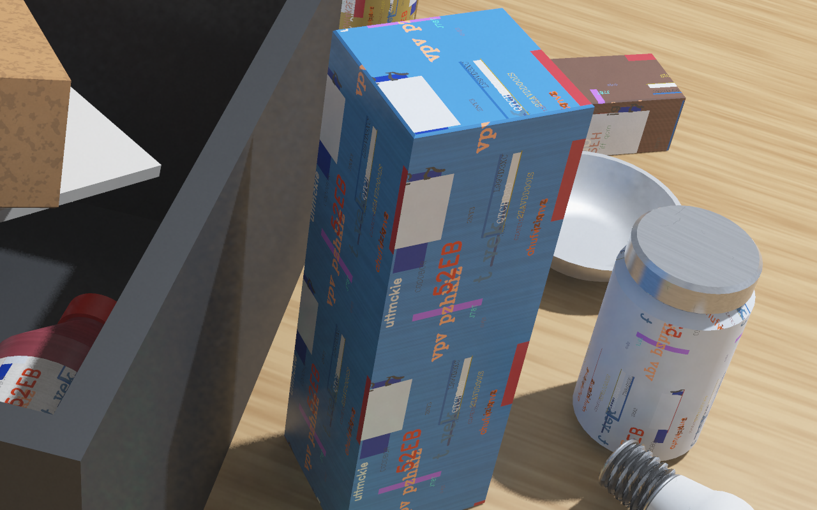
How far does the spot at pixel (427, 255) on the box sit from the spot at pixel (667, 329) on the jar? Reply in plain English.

Measured point to point, the spot at pixel (667, 329) on the jar and the spot at pixel (427, 255) on the box are 141 mm apart.

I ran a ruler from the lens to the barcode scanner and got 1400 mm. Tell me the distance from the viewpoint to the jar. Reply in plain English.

The camera depth at the jar is 548 mm.

